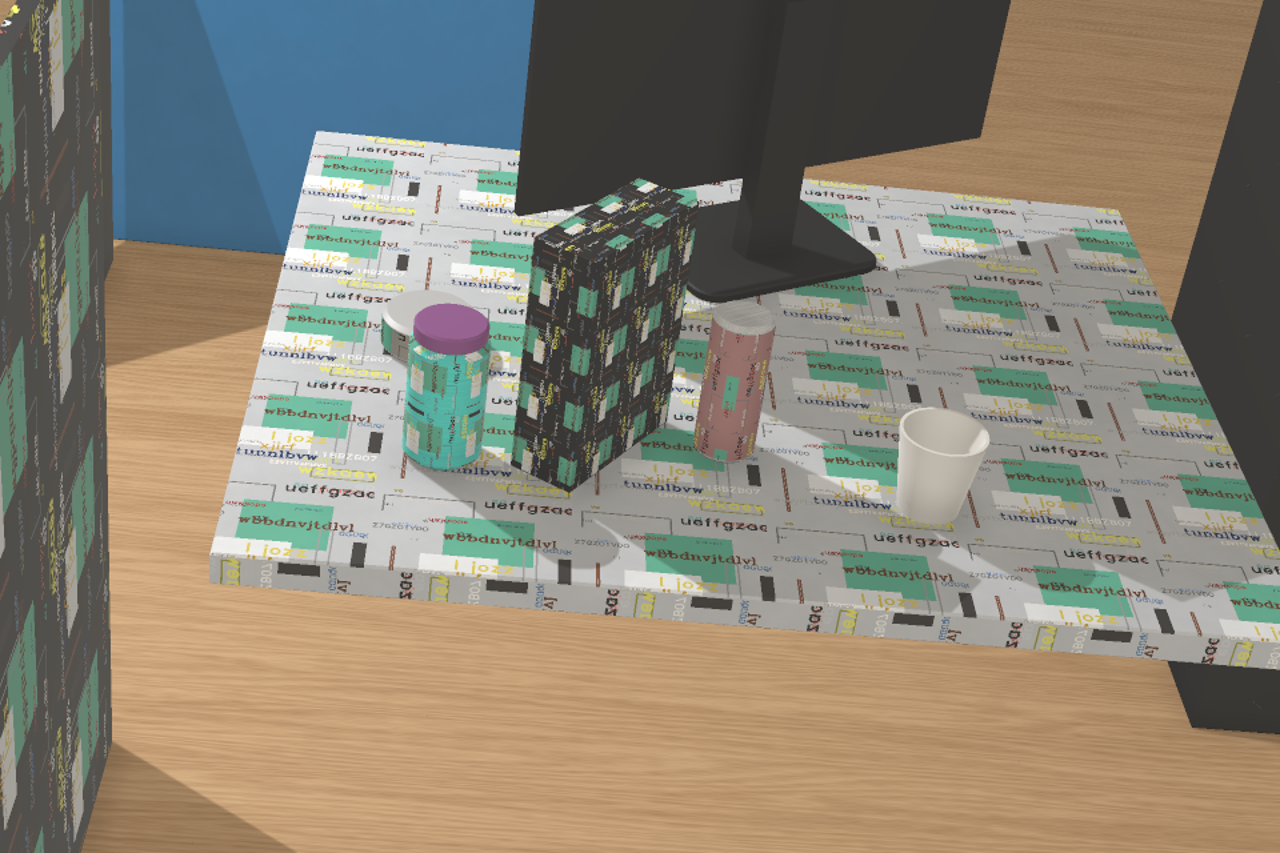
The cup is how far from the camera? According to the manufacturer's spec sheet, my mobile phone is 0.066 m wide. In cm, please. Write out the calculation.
True size: about 6.4 cm
Edge pixels: (899, 464), (977, 468)
Size in the image = sqrt((977 - 899)^2 + (468 - 464)^2) = 78 px
Focal length: about 2130 px
Depth = focal length * true size / size in the image = 2130 * 6.4 / 78 = 174.8 cm
